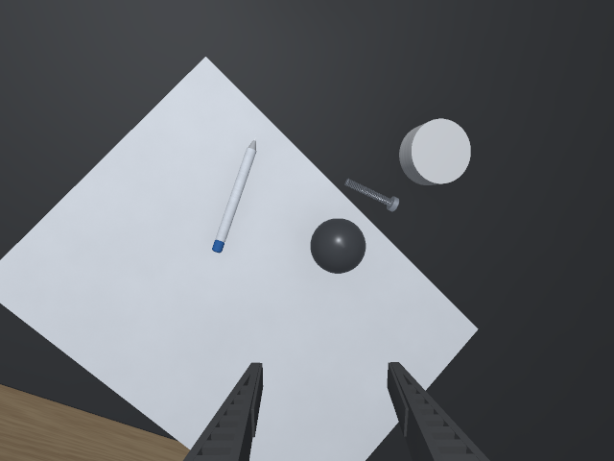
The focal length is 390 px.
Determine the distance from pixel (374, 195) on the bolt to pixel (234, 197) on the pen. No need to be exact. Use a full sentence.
The distance from pixel (374, 195) on the bolt to pixel (234, 197) on the pen is 10 centimetres.
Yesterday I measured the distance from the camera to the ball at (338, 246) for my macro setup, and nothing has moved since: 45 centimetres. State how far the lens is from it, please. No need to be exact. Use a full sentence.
Relative to the camera, the ball at (338, 246) sits at a depth of 45 centimetres.
